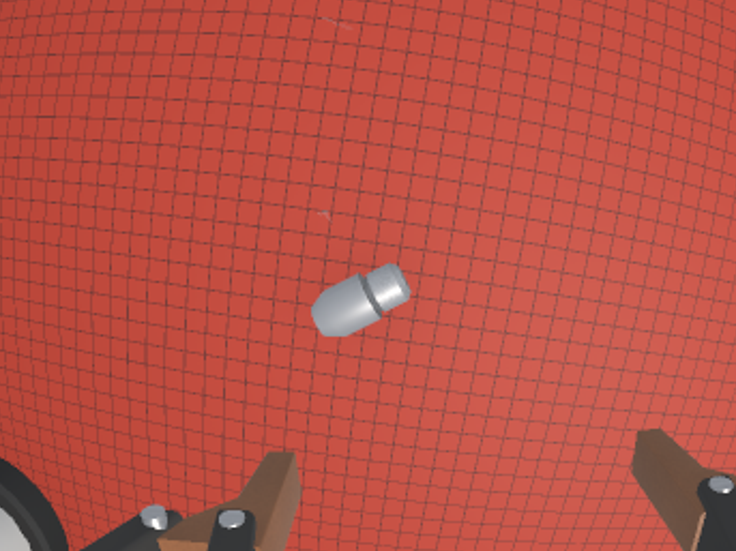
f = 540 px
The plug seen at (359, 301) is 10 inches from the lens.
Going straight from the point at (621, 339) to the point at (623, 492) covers 4.1 inches.
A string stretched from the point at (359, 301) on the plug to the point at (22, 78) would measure 9.7 inches.
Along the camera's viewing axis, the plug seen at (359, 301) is 10 inches out.
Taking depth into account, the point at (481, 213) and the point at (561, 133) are 2.3 inches apart.
